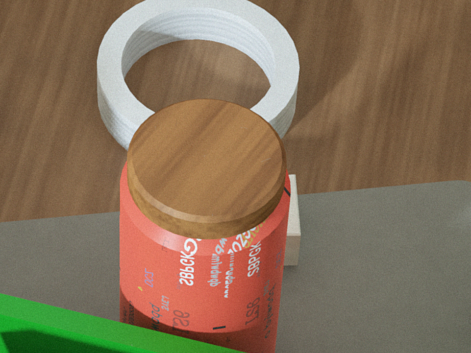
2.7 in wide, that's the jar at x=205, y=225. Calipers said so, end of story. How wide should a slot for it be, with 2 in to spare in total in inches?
4.7 in
